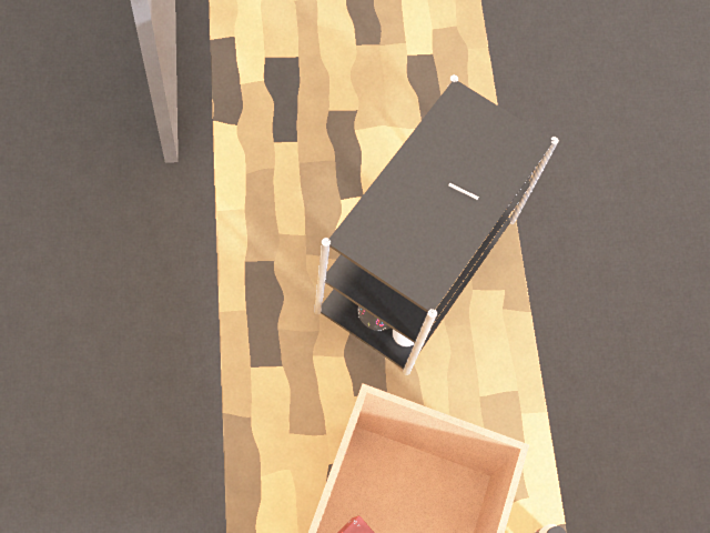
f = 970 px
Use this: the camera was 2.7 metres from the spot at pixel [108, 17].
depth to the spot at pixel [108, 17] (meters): 2.7
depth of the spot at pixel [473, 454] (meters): 1.52
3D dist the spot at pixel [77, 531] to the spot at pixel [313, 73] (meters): 1.14
